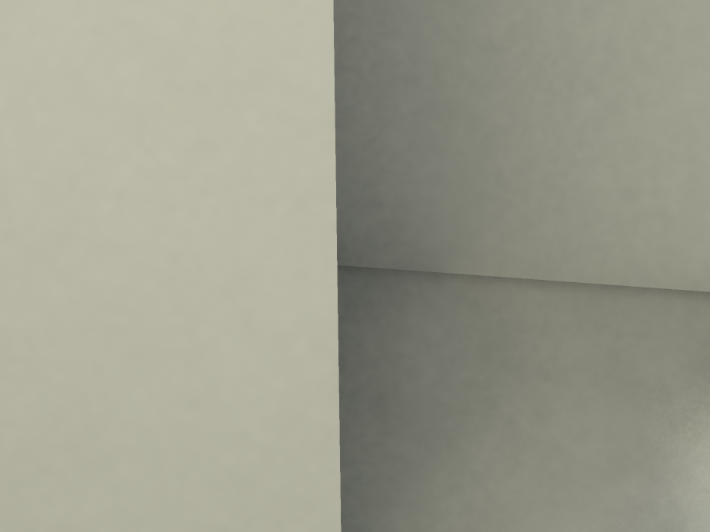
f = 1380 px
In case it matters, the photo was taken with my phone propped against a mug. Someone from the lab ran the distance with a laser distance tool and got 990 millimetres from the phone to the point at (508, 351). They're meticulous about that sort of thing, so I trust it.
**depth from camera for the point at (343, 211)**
1003 millimetres.

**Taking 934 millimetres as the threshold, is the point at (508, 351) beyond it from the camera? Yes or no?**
yes

